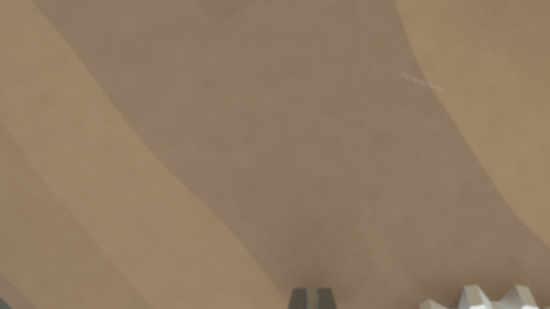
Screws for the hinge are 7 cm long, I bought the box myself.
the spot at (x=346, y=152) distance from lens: 11 cm
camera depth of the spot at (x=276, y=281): 12.3 cm
